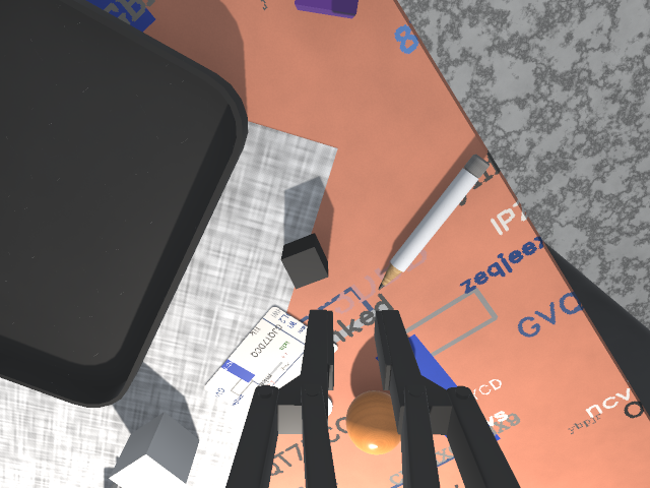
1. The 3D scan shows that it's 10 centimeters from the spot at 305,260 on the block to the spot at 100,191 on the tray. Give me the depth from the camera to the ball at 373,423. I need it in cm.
22.3
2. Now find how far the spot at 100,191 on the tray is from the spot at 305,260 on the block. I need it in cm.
10
